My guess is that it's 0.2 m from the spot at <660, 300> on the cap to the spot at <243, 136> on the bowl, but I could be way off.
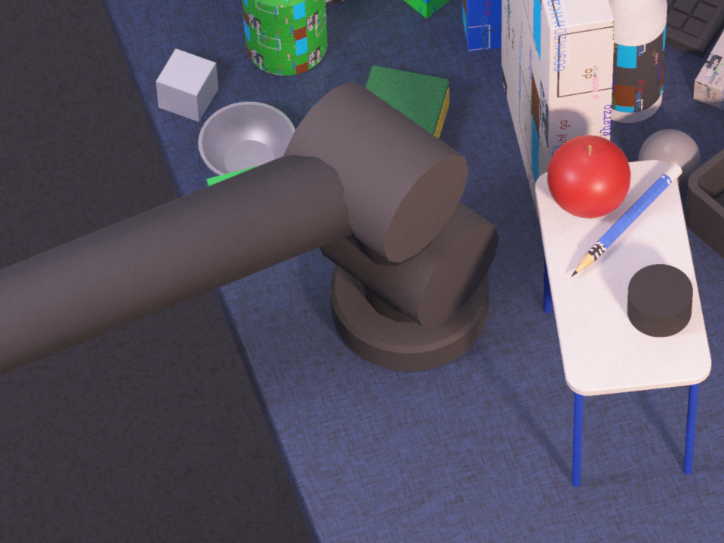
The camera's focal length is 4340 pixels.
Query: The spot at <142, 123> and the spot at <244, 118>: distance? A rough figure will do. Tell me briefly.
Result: The distance is about 0.9 m.
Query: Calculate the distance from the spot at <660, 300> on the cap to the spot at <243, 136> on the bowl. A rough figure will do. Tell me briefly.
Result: Around 0.5 m.
